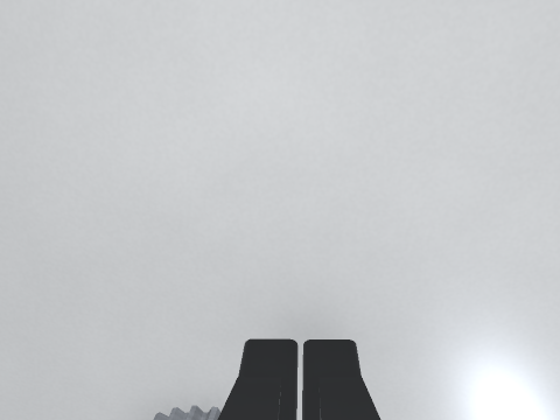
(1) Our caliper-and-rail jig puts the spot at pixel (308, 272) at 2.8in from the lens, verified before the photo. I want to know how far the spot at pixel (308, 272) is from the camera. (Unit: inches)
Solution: 2.8in
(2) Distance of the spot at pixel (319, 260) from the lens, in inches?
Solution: around 2.8in
